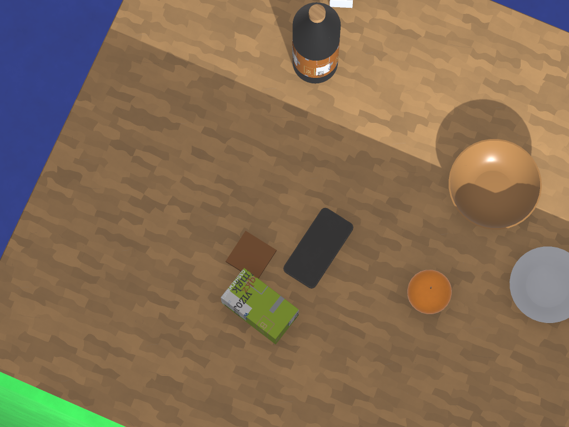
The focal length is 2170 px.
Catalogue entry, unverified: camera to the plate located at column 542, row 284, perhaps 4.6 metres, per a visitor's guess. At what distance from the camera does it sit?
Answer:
4.1 metres.
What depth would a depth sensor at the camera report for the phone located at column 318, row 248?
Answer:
4.1 metres.
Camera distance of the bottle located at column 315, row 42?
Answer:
3.9 metres.
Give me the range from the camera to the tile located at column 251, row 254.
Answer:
4.1 metres.
